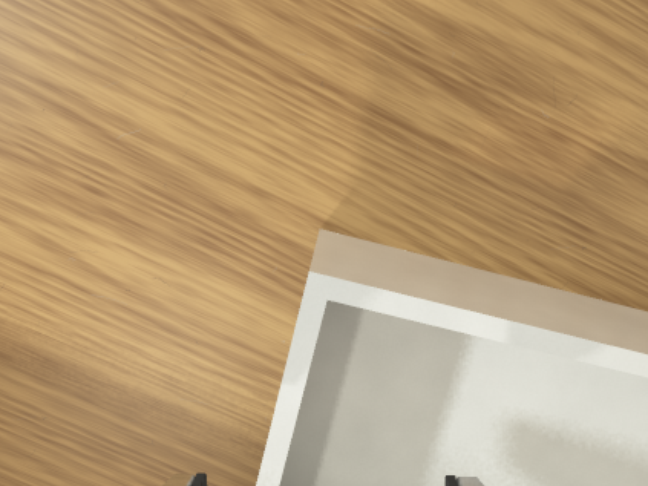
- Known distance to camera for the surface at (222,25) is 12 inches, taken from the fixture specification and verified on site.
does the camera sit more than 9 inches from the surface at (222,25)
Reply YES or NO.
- YES
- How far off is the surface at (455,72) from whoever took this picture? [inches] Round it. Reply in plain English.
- 12 inches from the camera.
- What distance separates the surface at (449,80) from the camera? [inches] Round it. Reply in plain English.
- It's 12 inches away.
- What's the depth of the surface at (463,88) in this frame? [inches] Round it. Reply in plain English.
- The camera is 12 inches from the surface at (463,88).
